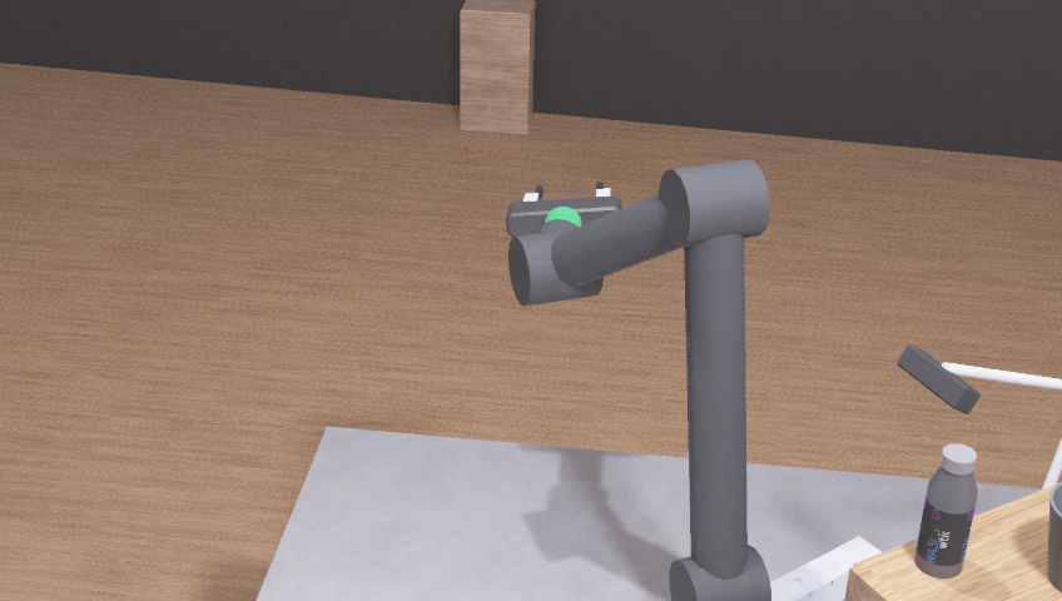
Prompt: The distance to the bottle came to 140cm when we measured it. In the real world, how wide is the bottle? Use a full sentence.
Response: For the bottle, the width is 4cm.

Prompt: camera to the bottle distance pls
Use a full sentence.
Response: The bottle sits 140cm from the camera.

